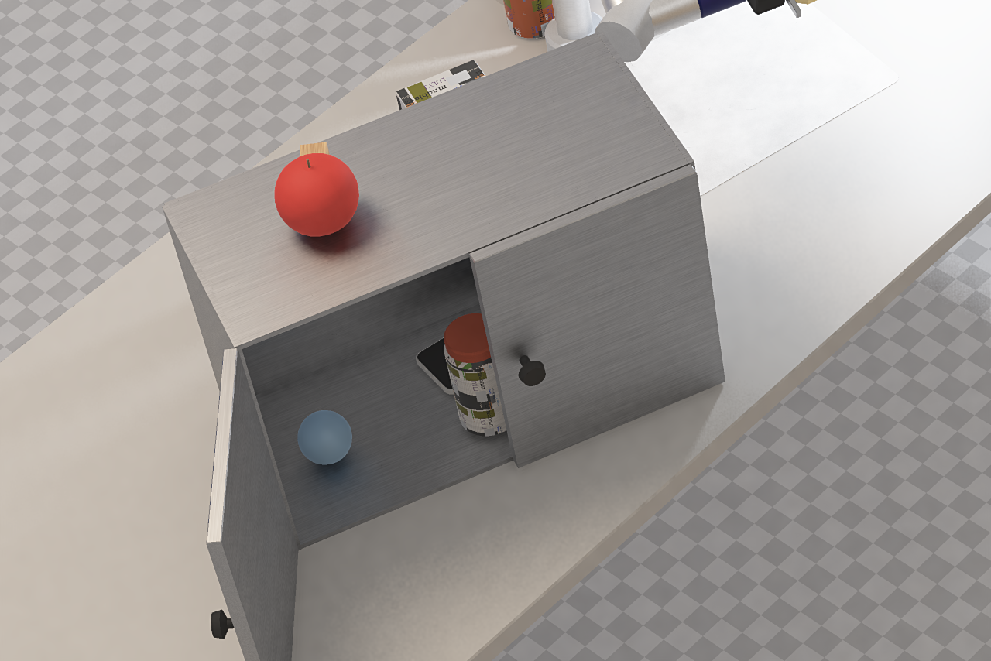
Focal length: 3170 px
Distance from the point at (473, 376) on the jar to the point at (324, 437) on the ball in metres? Approx. 0.17m
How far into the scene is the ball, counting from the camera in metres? Approx. 3.27m
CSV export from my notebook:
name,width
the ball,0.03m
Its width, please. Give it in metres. 0.03m
